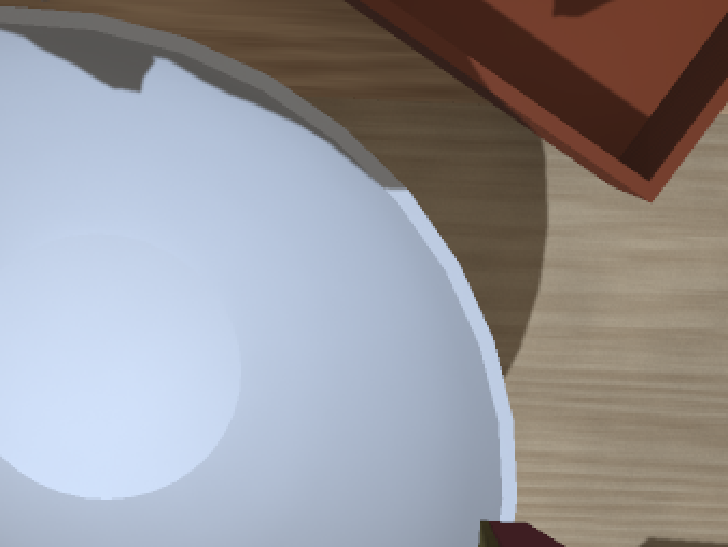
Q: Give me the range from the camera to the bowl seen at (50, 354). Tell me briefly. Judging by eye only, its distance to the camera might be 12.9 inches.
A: In camera coordinates, the bowl seen at (50, 354) has a depth of 10.1 inches.
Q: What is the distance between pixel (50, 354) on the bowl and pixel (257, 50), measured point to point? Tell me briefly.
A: The direct distance between pixel (50, 354) on the bowl and pixel (257, 50) works out to 4.1 inches.
